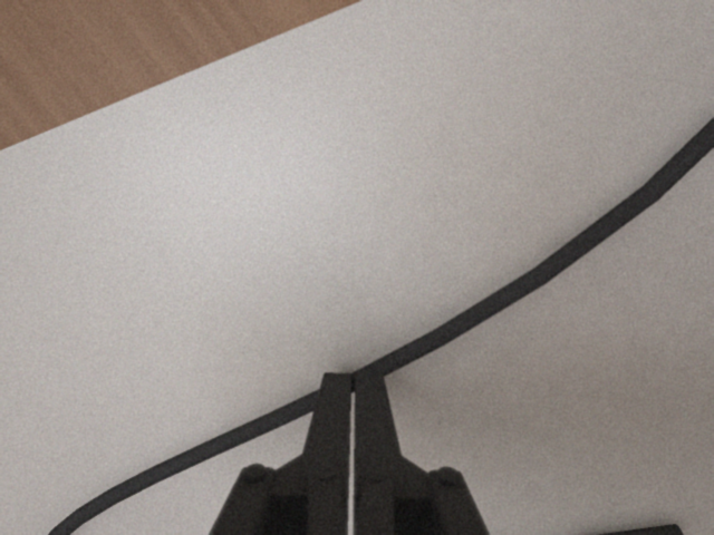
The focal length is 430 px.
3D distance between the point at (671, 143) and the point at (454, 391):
0.1 m.
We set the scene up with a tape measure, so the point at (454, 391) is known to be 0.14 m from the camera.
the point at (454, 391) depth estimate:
0.14 m.
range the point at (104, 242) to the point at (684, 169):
0.17 m.
